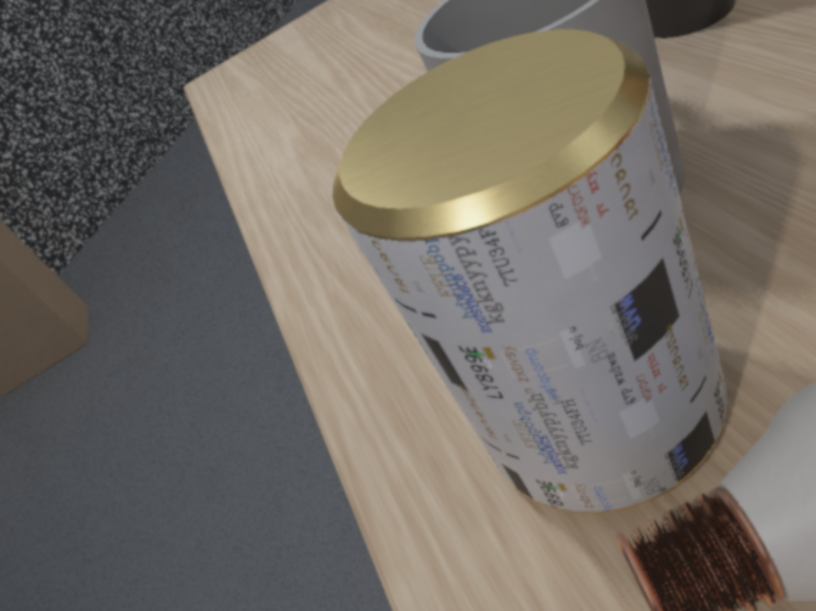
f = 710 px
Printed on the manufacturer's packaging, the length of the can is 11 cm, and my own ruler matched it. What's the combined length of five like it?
55 cm
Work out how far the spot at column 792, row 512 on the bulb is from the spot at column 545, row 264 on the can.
6 cm
